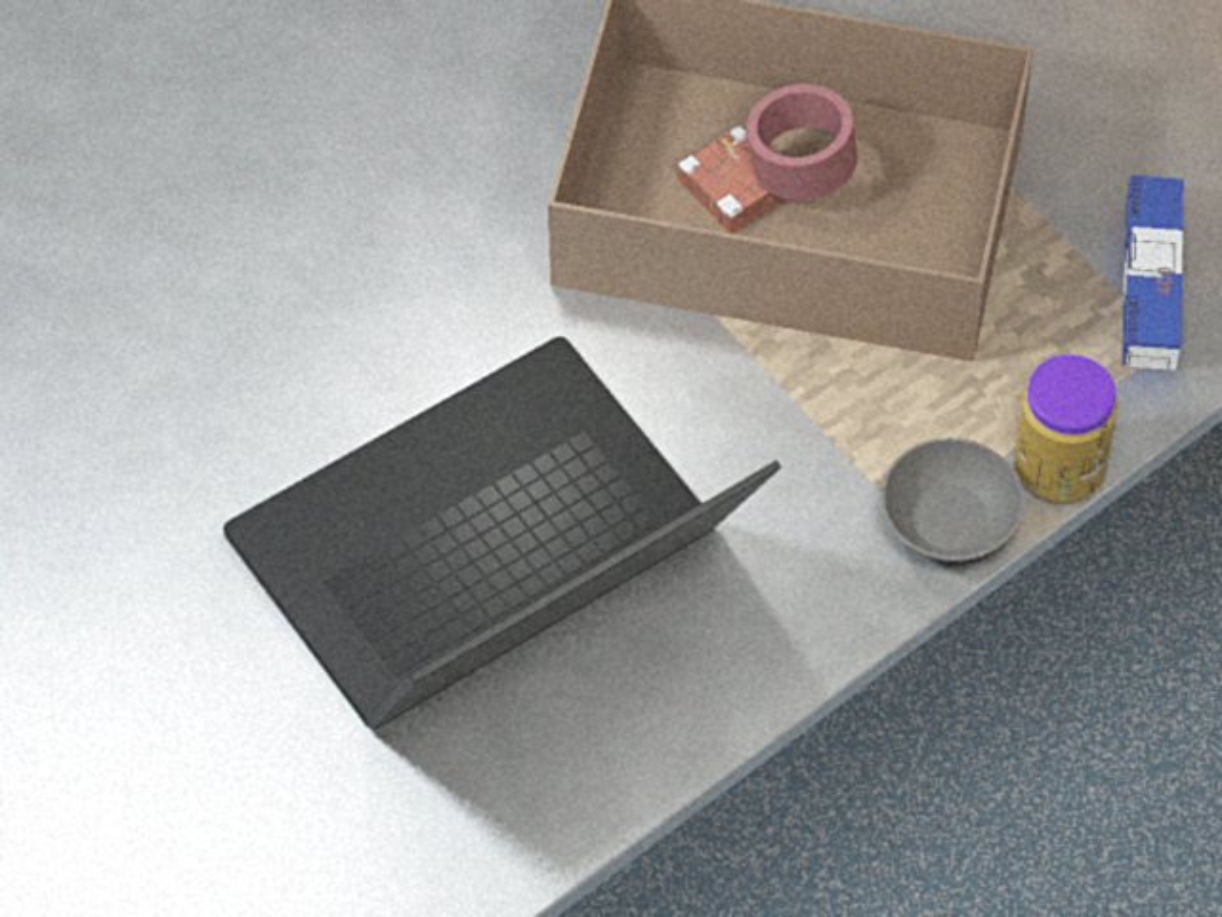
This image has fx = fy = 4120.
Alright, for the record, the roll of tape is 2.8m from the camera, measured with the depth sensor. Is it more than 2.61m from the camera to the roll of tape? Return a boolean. True
